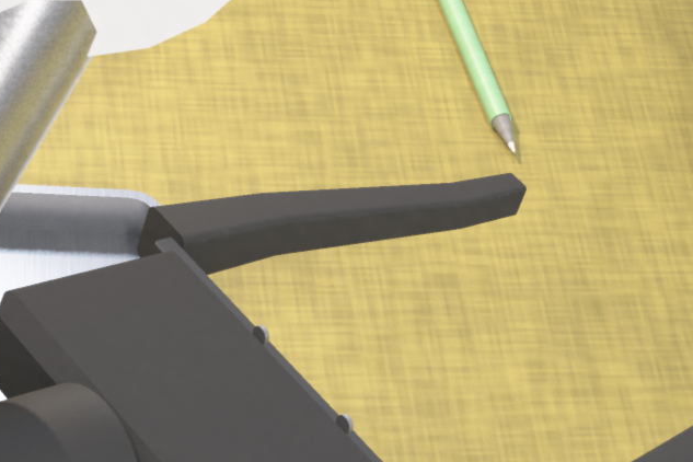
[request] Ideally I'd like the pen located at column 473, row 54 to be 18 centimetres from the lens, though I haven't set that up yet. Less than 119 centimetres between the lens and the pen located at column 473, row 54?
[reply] Yes.
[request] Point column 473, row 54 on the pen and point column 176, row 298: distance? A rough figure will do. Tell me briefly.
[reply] Looks like 42 centimetres.
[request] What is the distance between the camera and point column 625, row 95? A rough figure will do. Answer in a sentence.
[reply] It's 100 centimetres away.
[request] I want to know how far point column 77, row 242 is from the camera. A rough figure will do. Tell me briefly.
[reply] Around 90 centimetres.
